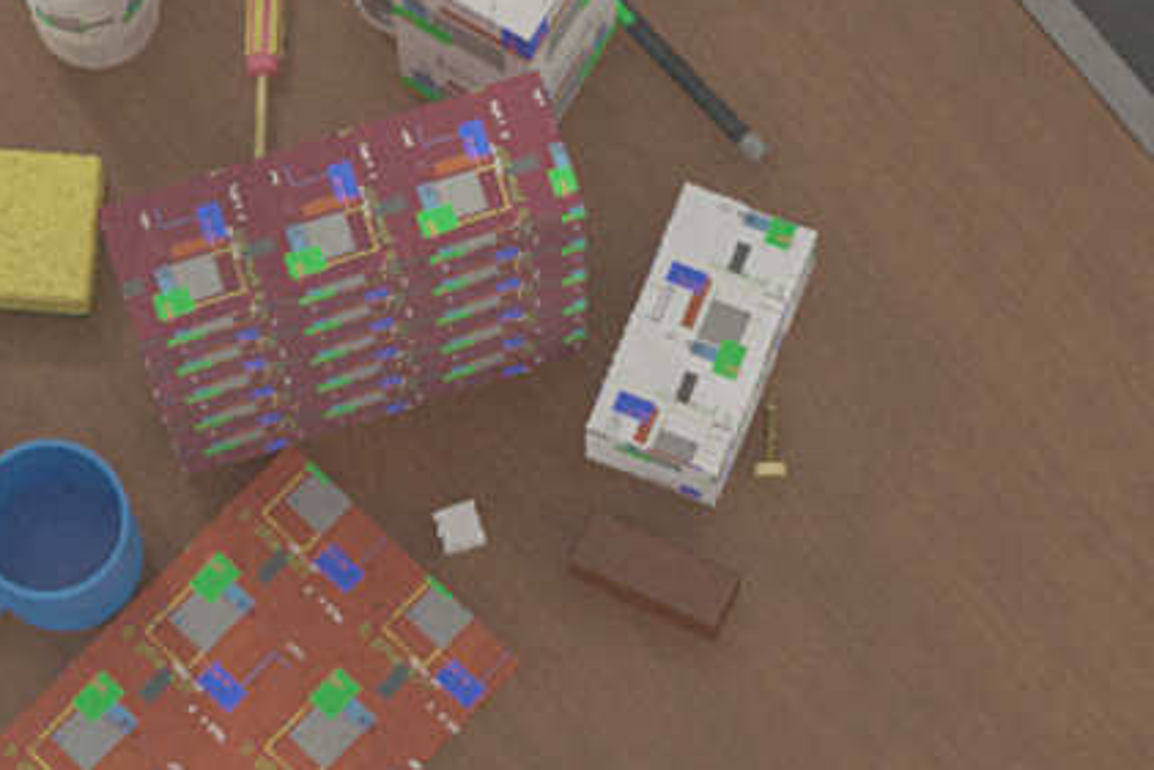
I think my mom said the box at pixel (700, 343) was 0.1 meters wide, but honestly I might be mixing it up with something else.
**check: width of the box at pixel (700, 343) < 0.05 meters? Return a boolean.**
false

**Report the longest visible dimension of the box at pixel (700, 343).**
0.13 meters

